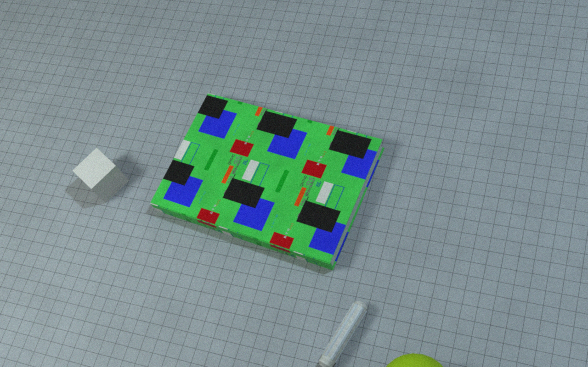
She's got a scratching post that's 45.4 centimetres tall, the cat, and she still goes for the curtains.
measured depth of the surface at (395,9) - 94.3 centimetres
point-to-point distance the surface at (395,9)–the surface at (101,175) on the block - 40.1 centimetres
